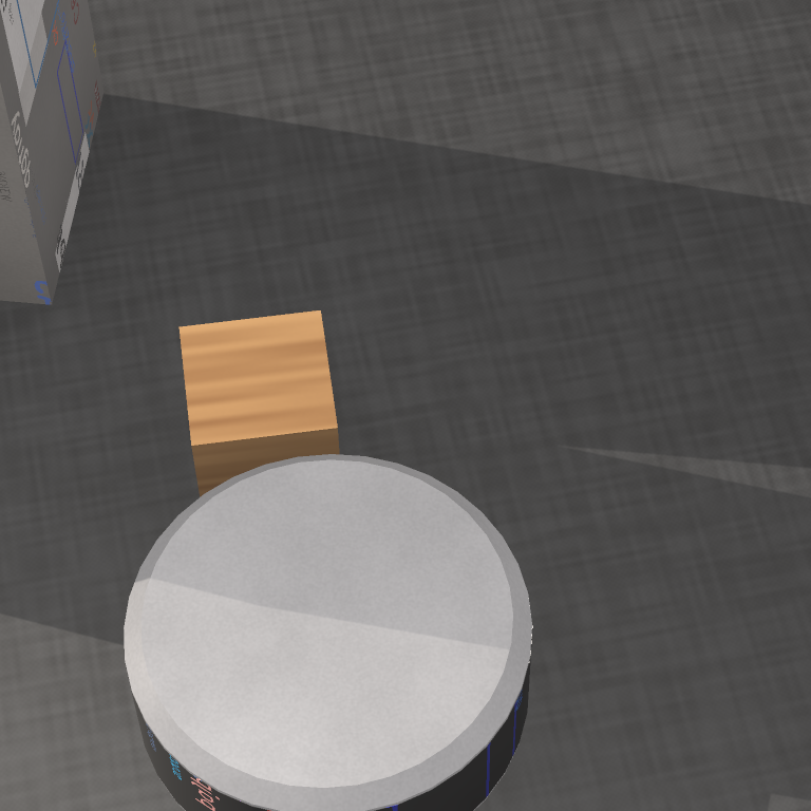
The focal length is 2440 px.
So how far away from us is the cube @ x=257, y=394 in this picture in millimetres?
538
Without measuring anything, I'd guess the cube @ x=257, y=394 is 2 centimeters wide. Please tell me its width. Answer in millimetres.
32
